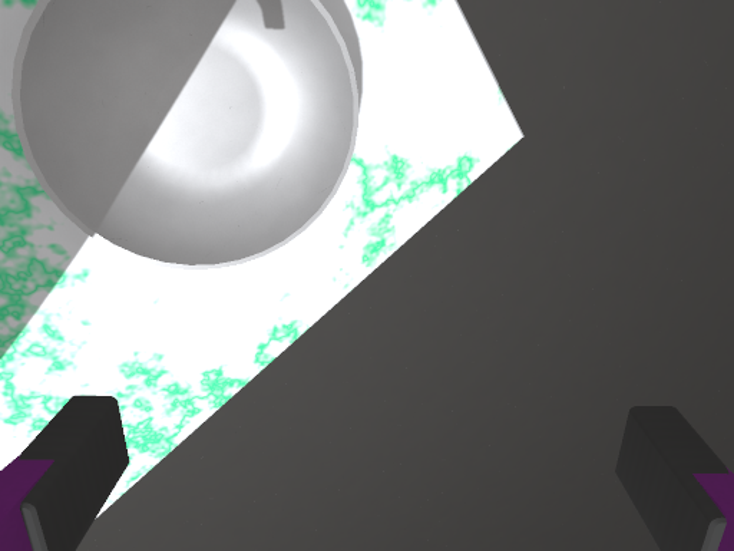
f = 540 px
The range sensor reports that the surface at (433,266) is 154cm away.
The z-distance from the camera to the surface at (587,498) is 268cm.
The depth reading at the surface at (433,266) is 154cm.
